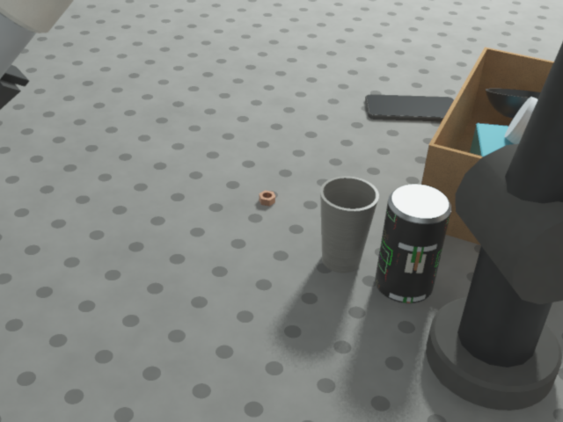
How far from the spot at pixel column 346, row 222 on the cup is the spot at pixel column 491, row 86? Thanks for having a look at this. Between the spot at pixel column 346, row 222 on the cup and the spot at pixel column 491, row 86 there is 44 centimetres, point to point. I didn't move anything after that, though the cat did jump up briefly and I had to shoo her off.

44 centimetres

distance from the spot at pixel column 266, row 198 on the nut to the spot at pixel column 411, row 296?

24.2 centimetres

